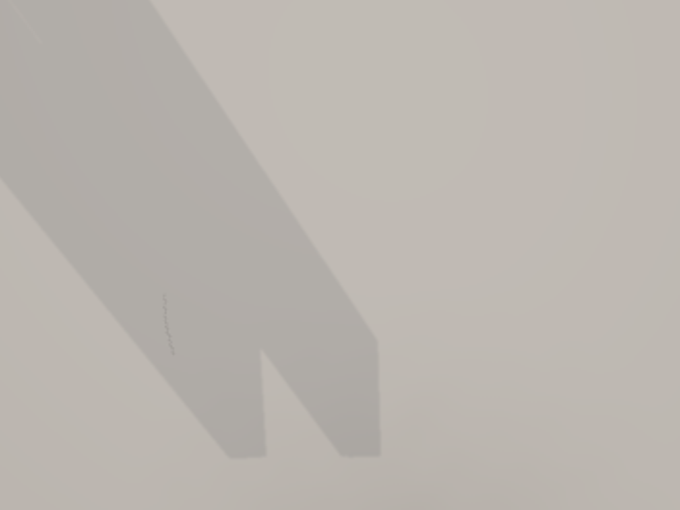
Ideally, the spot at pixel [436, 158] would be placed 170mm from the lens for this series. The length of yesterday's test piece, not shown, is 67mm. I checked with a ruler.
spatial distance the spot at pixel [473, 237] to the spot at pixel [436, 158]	15mm.
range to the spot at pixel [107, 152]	155mm.
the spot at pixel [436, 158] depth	151mm.
